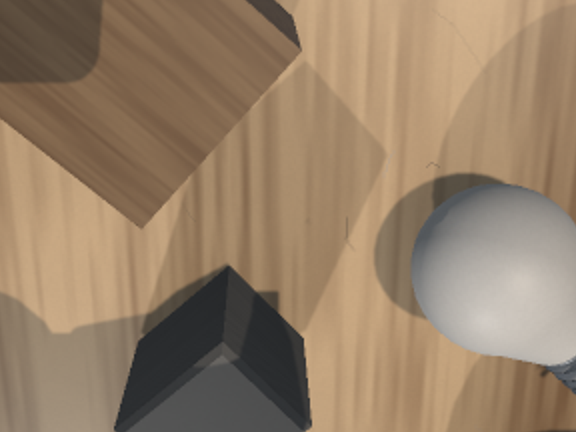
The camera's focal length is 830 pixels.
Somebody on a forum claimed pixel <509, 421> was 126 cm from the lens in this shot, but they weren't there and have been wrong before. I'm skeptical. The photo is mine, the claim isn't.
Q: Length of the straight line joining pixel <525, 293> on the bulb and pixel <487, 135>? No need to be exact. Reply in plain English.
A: About 4 cm, straight-line.
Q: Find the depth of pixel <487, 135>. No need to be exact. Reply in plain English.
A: The camera is 17 cm from pixel <487, 135>.
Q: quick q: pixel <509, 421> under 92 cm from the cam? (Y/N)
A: Y
